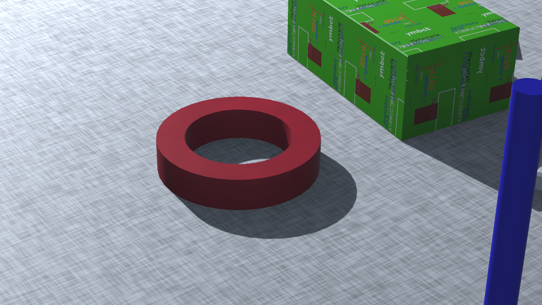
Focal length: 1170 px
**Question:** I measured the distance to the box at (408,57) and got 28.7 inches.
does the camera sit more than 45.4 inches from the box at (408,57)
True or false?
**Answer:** false

